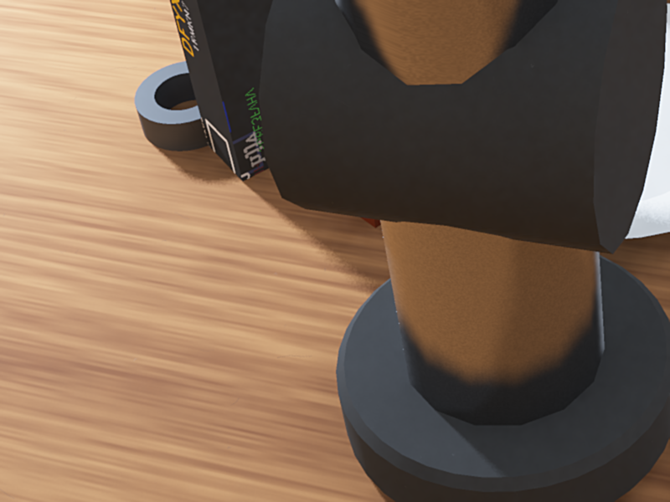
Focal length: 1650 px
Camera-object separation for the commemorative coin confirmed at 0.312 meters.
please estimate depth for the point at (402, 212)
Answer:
0.58 meters.
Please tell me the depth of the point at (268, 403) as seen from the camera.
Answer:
0.736 meters.
